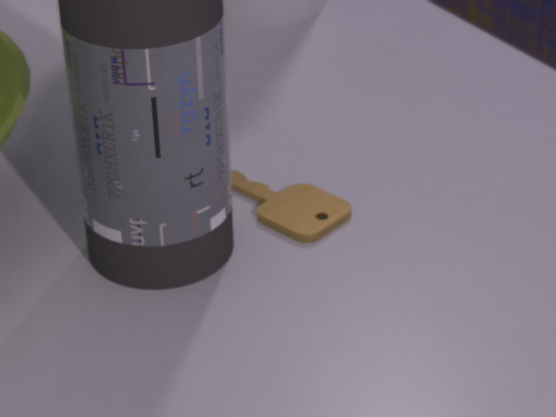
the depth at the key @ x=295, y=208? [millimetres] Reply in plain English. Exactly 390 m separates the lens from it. Roughly 389 mm. The 390 m figure must have the wrong number or unit.
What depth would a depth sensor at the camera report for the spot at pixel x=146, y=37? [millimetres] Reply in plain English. Looks like 319 mm.
